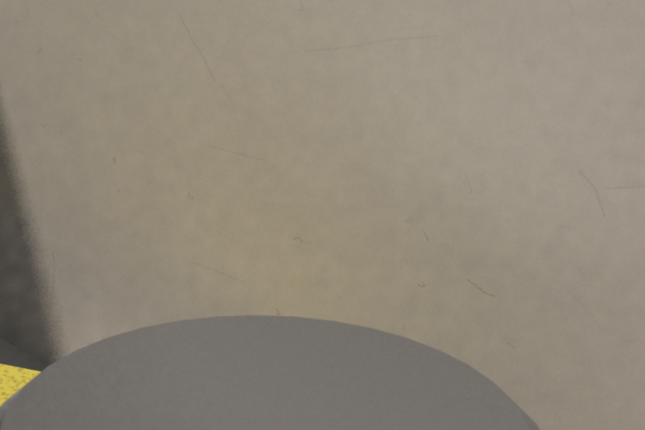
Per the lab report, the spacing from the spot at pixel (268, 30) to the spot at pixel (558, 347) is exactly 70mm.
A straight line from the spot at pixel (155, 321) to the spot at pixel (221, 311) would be 19mm long.
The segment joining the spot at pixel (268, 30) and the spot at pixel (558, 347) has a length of 70mm.
